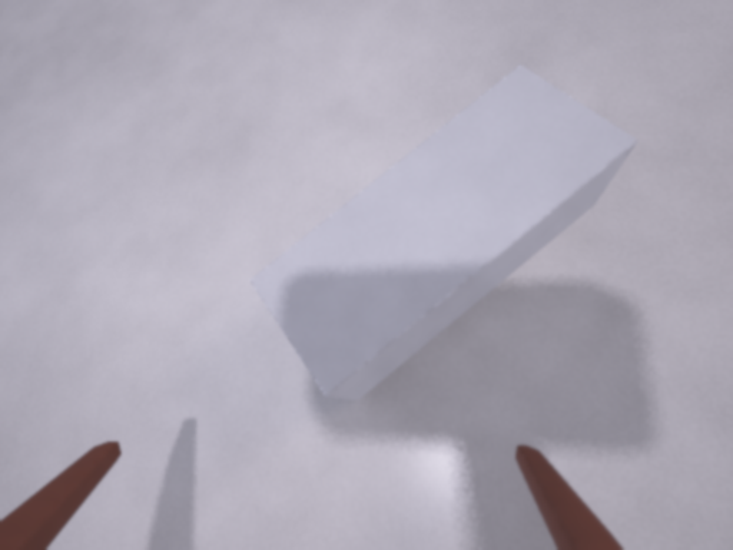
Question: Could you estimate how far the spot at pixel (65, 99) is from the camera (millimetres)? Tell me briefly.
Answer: 165 mm, roughly.

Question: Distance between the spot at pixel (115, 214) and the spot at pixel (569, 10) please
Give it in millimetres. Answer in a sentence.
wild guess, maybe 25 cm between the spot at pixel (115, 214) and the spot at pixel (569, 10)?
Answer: It's about 169 mm.

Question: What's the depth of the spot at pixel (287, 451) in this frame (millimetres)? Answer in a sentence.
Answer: Its depth is about 94 mm.

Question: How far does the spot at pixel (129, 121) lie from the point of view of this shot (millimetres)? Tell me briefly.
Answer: About 150 mm from the camera.

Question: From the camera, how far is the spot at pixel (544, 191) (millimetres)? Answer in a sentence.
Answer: It's 74 mm away.

